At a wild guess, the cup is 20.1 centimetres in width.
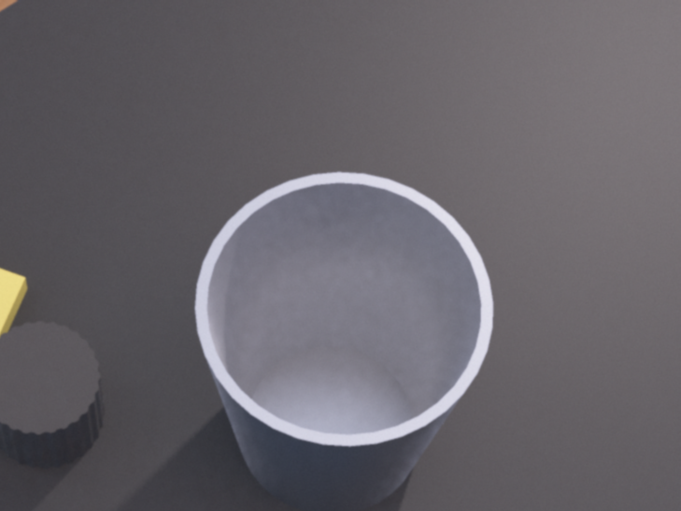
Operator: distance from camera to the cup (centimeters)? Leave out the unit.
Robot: 71.2
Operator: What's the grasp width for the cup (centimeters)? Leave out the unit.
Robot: 7.7
